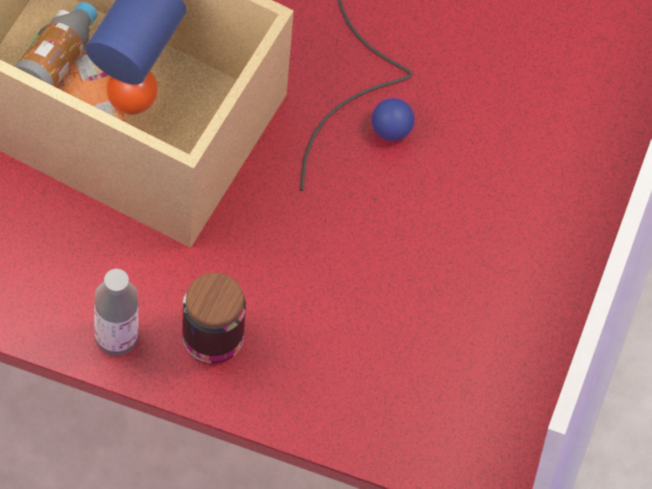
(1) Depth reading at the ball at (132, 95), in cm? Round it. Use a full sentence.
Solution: The depth of the ball at (132, 95) is 469cm.
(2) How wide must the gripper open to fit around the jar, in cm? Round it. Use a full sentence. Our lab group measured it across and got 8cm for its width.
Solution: In reality, the jar is 8cm wide.
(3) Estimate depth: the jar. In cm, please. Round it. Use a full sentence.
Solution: The distance between the lens and the jar is 470cm.
